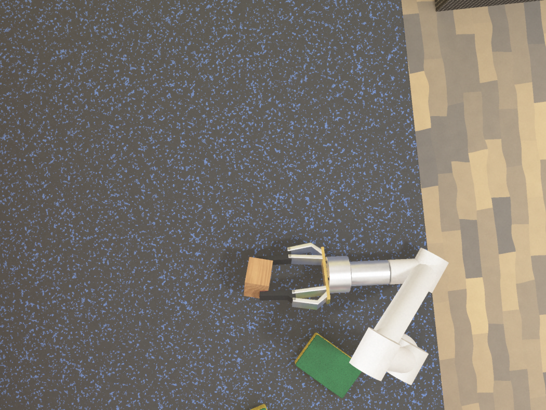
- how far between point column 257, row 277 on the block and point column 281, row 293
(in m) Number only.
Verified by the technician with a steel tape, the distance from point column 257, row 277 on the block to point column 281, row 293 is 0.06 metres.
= 0.06
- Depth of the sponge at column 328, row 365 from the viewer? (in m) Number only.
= 2.13
